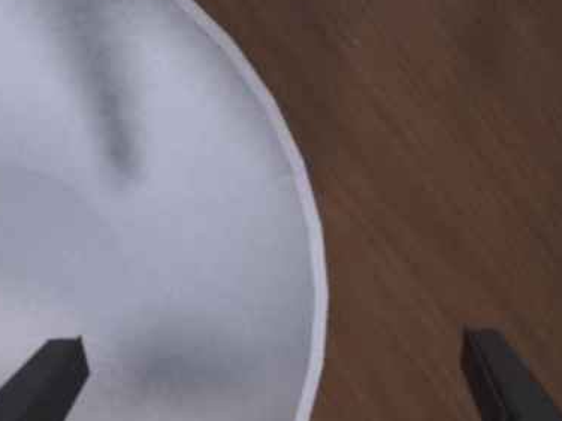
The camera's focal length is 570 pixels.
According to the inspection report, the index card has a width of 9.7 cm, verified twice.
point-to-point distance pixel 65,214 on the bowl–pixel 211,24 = 7.5 cm.
